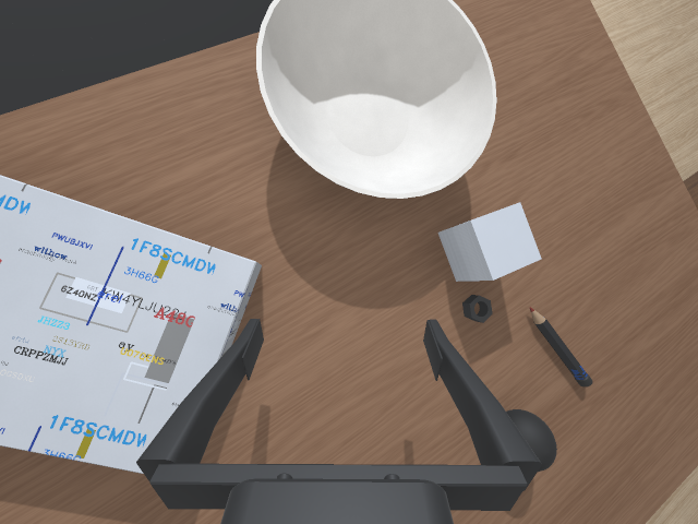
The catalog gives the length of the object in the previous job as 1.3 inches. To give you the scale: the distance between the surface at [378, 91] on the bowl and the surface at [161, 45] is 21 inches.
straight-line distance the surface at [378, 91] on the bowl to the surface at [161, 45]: 21 inches
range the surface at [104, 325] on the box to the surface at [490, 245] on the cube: 12 inches
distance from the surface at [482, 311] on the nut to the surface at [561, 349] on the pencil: 4 inches
